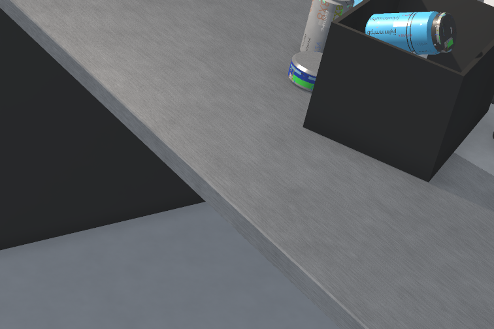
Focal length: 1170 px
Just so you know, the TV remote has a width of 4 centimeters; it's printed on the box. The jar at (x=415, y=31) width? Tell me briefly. 6 centimeters
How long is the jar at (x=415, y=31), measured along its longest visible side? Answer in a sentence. It's 12 centimeters long.
